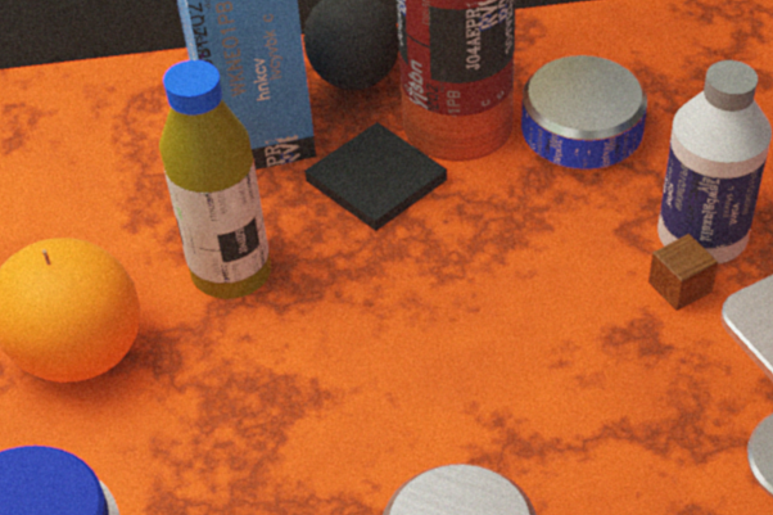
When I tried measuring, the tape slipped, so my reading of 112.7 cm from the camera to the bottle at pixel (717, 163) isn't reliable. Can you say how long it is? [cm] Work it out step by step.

Distance ≈ 84.9 cm
Edge pixels: (697, 242), (737, 61)
Size in the image = √((737 − 697)² + (242 − 61)²) = 185 px
Focal length ≈ 1390 px
Physical size = distance × size in the image / focal length = 84.9 × 185 / 1390 = 11.3 cm
